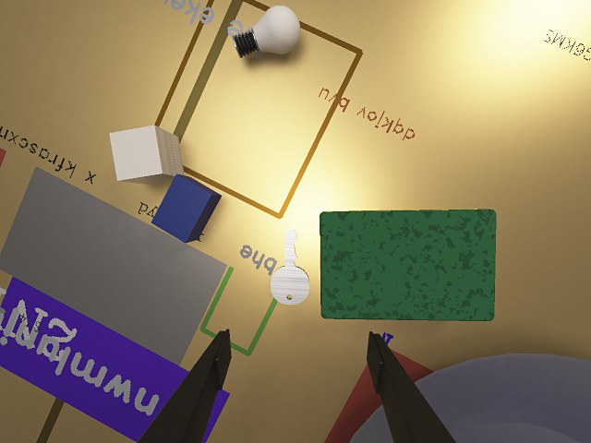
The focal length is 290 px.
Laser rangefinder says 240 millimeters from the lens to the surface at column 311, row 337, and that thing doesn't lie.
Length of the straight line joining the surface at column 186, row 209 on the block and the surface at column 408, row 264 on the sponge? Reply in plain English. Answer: It comes to 167 millimeters.
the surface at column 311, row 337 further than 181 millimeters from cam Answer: Yes.
